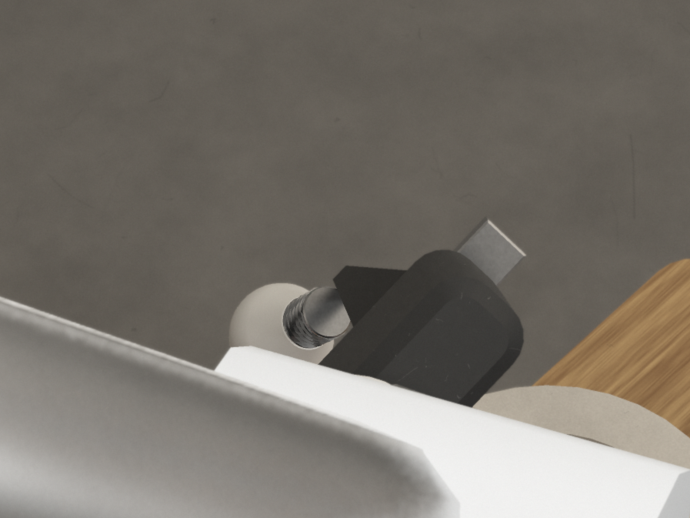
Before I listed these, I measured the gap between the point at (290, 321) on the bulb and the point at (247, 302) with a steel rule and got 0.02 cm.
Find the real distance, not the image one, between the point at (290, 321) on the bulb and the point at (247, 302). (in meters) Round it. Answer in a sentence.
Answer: About 0.02m, going by the photo. Is 0.02 cm a typo?
